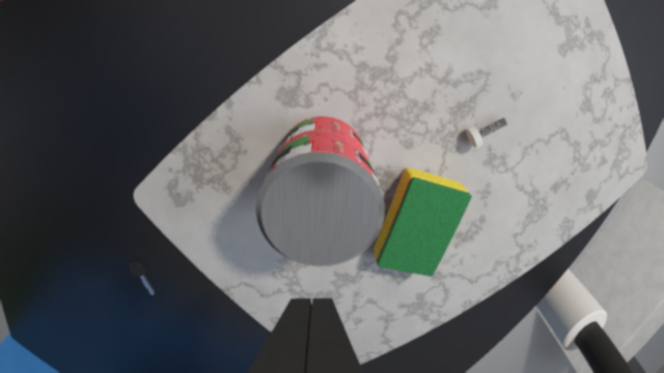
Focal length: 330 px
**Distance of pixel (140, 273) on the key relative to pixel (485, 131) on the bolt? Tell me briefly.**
Somewhere around 15.5in.

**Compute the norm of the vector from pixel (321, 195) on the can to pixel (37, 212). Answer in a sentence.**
I get 15.6in.

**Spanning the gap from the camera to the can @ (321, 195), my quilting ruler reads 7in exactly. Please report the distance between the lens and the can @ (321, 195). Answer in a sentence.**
I'll go with the given 7in.

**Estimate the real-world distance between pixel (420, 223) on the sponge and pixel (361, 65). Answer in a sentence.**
I get 5.6in.

